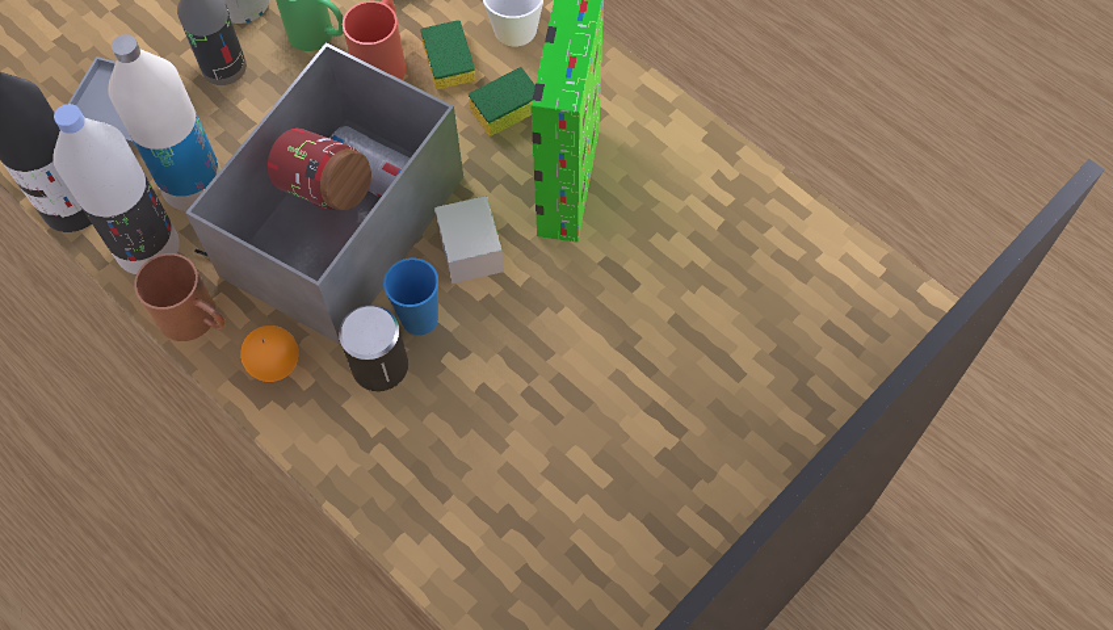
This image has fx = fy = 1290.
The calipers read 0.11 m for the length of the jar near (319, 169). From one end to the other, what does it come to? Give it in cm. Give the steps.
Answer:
Real size = 11.0 cm (from the question)
Answer: 11.0 cm
